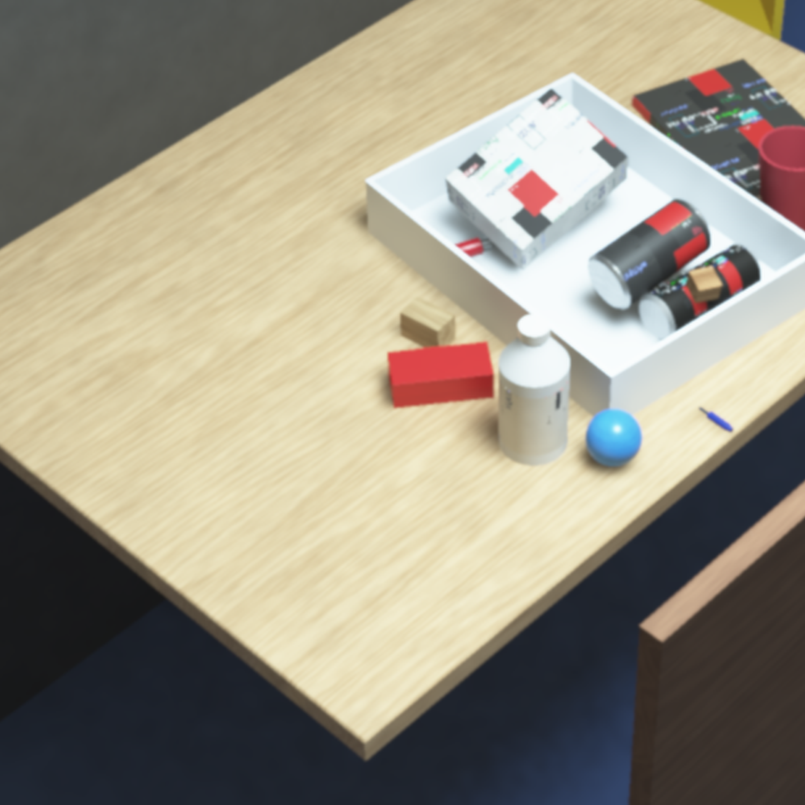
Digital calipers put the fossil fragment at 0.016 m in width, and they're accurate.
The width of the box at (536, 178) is 0.17 m.
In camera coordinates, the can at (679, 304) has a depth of 2.25 m.
